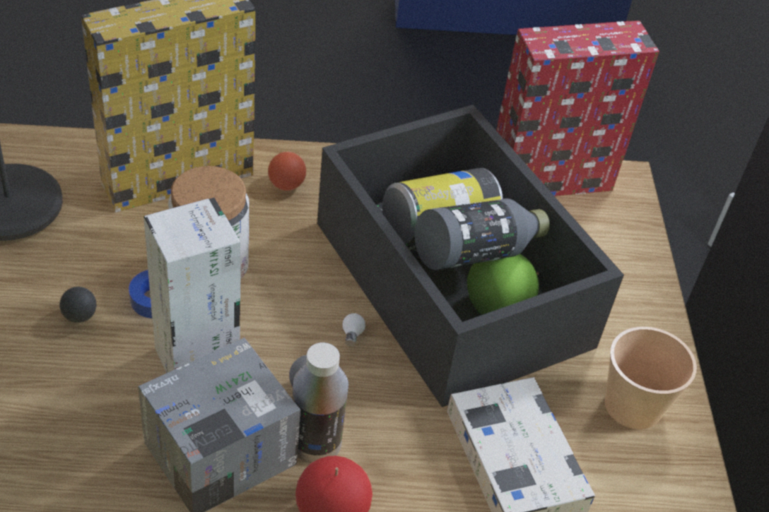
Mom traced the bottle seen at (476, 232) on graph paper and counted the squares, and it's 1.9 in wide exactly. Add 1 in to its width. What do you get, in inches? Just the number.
2.9
